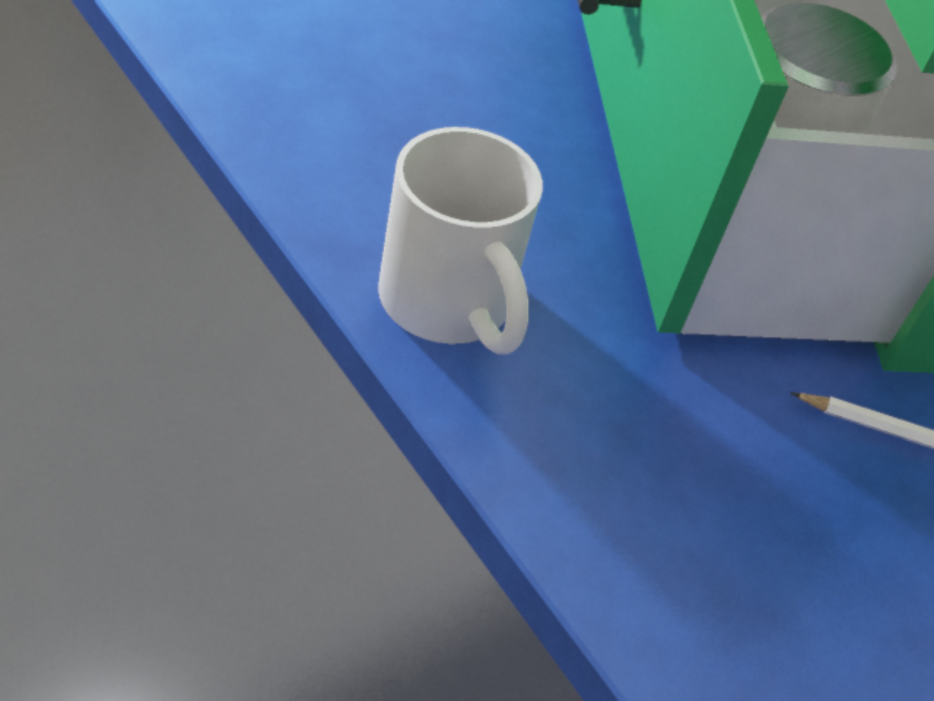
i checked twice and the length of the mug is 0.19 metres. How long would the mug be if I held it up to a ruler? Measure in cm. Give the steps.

Real span = 19.0 cm (from the question)
No estimate is needed, so the answer is 19.0 cm.
